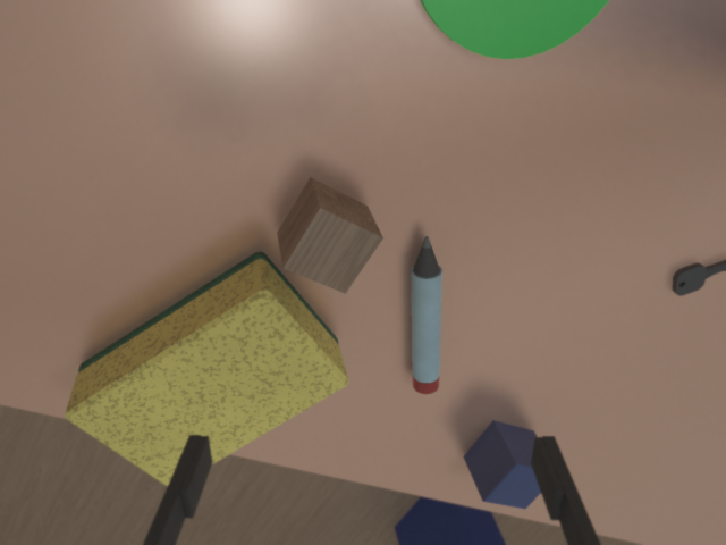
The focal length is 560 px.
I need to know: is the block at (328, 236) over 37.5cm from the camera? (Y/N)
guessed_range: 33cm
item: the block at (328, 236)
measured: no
N.
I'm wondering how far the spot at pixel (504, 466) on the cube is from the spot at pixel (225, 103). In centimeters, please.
Approx. 27.1cm.
